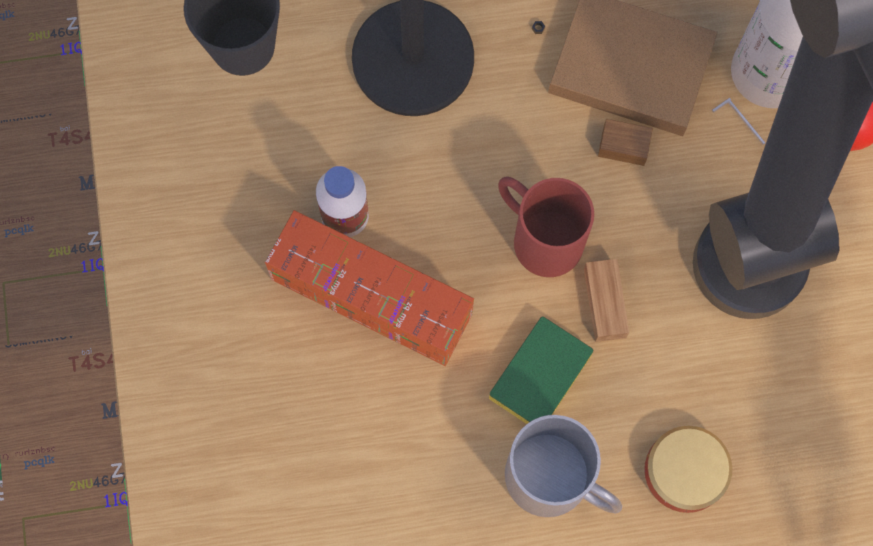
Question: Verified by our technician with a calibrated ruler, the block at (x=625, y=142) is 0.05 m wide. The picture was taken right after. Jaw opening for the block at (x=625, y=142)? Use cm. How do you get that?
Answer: Physical size: about 5.0 cm, as given
Answer: 5.0 cm
